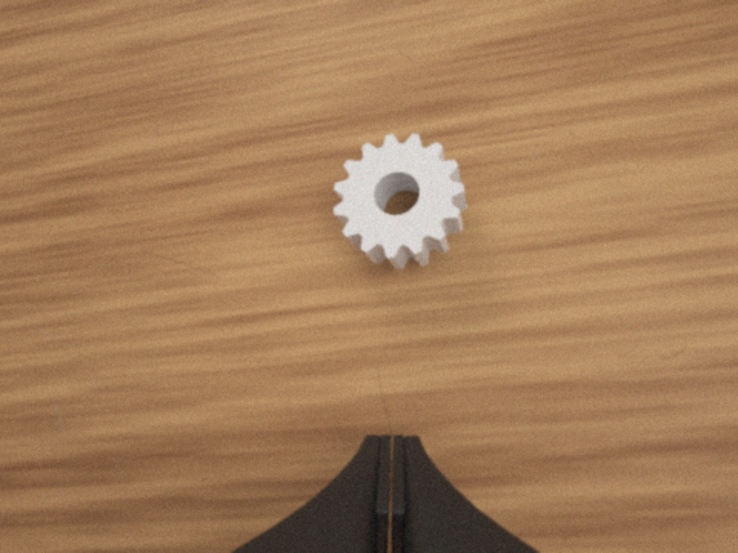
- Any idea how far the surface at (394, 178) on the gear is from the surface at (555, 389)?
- 70 millimetres
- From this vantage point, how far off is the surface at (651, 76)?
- 131 millimetres
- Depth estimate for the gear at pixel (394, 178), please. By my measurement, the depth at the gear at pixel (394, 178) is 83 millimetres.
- 83 millimetres
